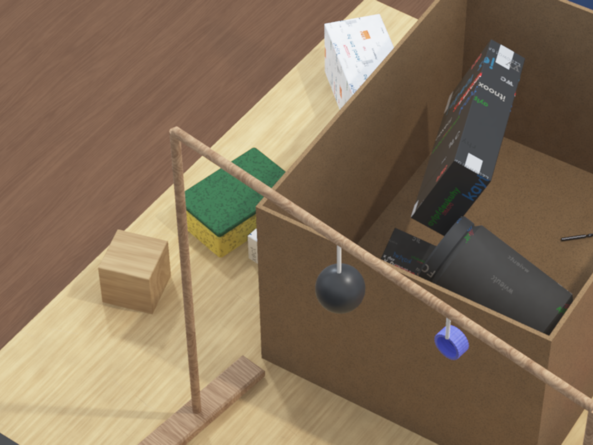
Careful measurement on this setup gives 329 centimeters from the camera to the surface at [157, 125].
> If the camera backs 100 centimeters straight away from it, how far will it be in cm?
That comes to 429 centimeters.
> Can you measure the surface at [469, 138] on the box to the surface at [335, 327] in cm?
22 centimeters
